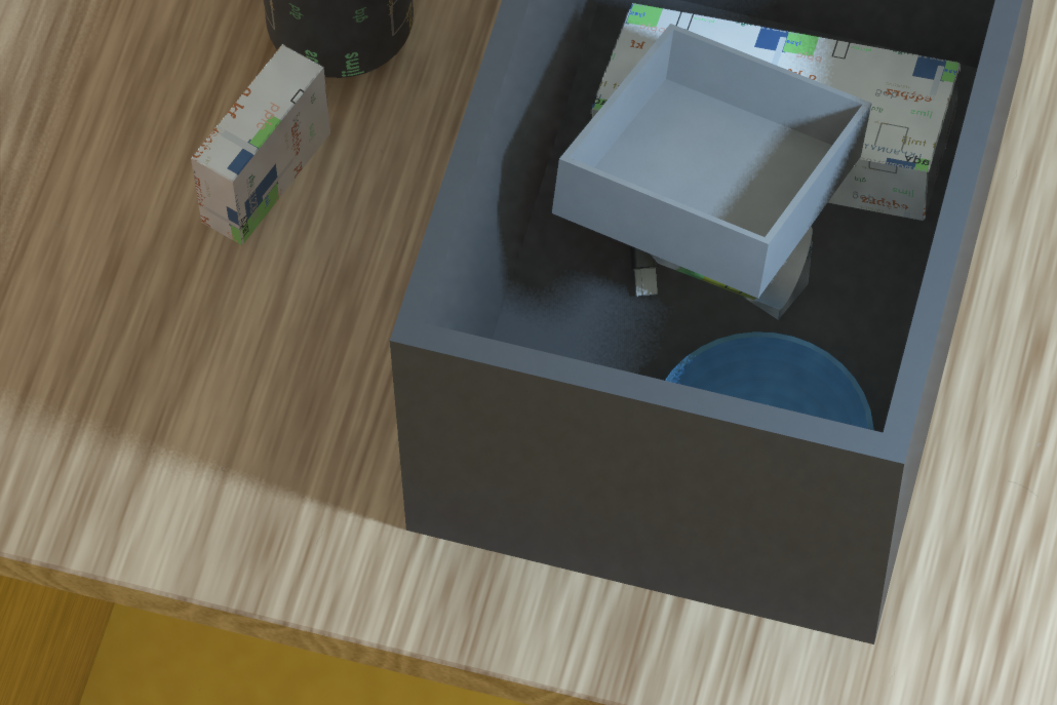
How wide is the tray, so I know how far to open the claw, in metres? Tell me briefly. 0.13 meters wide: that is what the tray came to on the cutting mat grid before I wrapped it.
0.13 meters, going by the figure you gave.

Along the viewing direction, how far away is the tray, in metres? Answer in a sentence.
It's 2.14 meters away.

